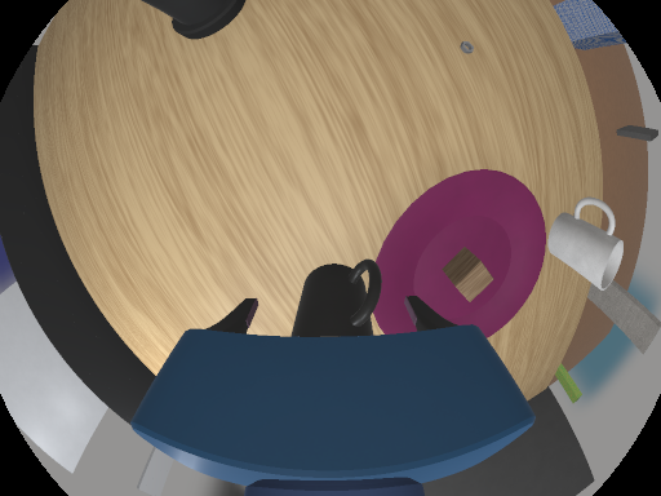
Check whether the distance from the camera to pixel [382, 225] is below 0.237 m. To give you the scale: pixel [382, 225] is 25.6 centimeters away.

No

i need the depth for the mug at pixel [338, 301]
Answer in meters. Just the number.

0.207

